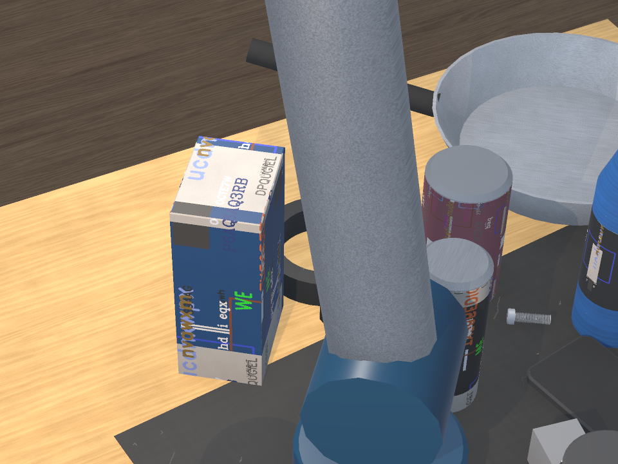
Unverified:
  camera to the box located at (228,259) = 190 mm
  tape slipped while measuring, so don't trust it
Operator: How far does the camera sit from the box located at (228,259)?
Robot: The range from the camera to the box located at (228,259) is 1055 mm.
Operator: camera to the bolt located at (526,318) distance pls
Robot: The z-distance from the camera to the bolt located at (526,318) is 1183 mm.
